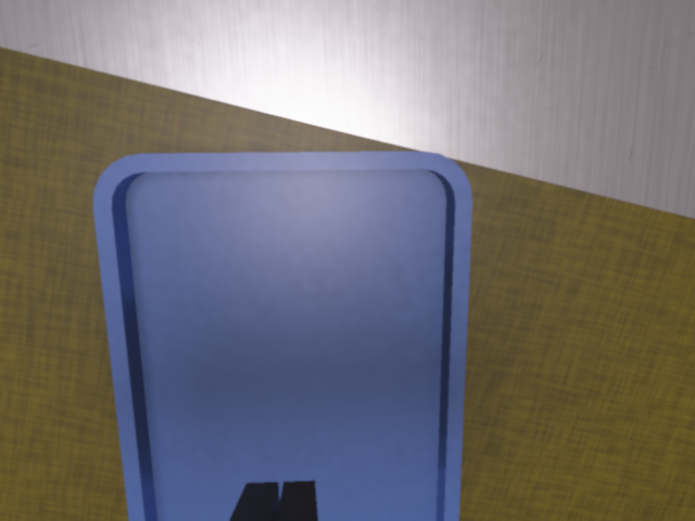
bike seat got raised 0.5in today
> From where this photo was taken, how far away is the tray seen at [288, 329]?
about 6.3in
